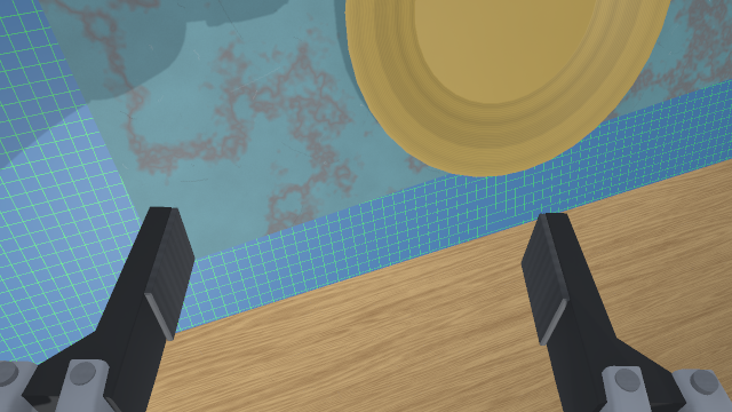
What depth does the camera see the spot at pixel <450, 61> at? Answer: I'd estimate 401 millimetres.
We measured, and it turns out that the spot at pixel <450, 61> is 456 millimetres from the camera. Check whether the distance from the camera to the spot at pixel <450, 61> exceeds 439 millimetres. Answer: yes
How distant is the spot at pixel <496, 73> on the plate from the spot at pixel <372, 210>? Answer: I get 161 millimetres.
